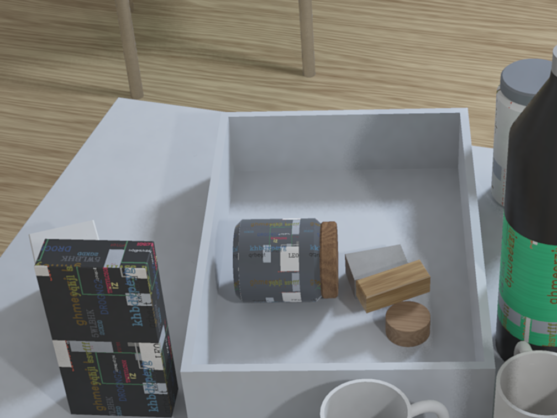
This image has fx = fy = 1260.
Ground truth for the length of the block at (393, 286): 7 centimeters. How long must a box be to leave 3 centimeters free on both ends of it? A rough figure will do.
13 centimeters.
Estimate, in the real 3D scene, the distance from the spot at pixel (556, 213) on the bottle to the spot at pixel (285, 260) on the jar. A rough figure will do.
27 centimeters.
